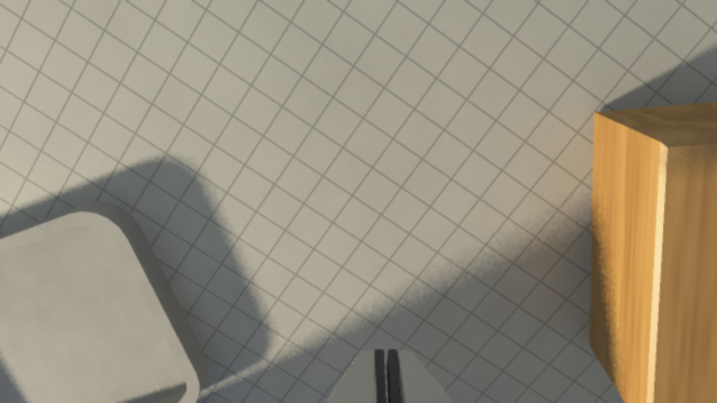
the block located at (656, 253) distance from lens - 16 cm
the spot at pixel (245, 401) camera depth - 24 cm
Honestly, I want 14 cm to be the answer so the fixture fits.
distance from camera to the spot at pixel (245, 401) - 24 cm
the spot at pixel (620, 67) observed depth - 20 cm
